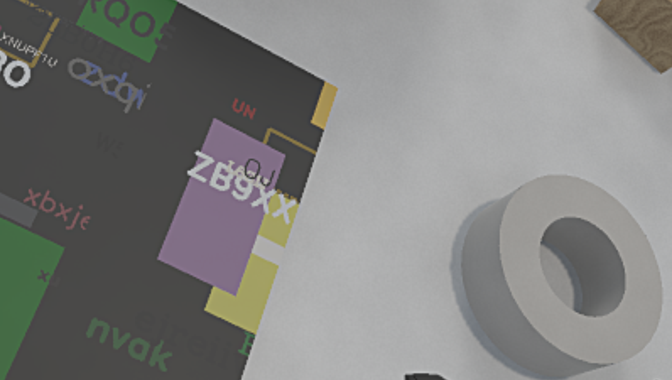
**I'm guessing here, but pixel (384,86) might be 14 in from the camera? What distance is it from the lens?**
12 in

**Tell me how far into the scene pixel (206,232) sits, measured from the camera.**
9.6 in

